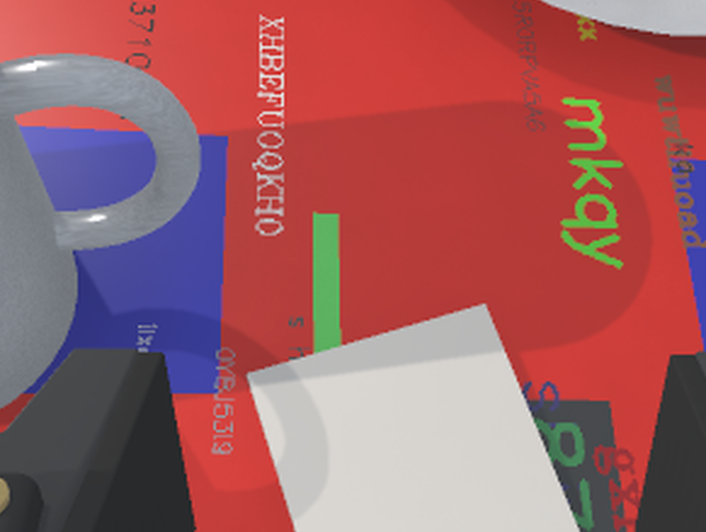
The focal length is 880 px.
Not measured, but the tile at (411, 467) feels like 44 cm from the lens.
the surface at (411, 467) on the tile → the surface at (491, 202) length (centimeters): 8.8
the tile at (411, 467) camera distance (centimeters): 23.3
